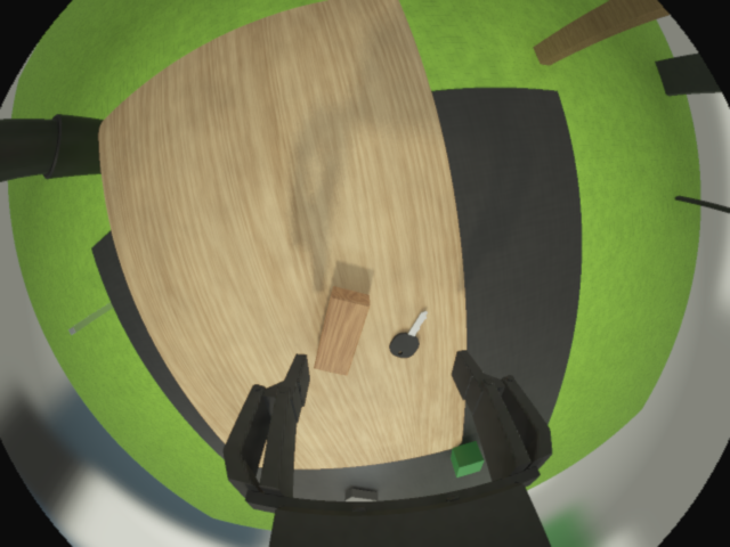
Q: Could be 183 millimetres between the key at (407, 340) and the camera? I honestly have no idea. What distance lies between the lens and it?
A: 196 millimetres
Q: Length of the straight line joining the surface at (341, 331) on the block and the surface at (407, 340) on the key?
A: 58 millimetres
